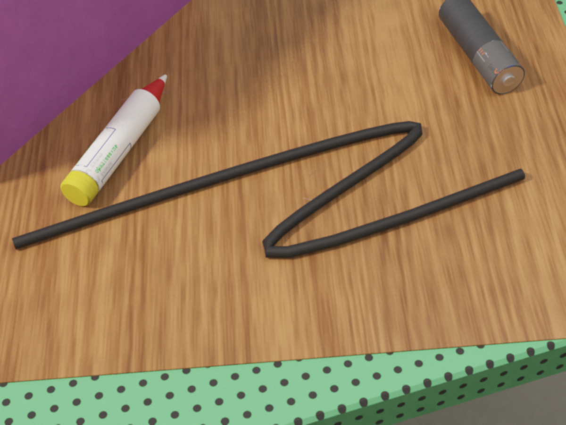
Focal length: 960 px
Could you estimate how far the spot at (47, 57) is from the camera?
52.5 centimetres
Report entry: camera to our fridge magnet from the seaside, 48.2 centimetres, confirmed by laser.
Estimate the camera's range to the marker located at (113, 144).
51.3 centimetres
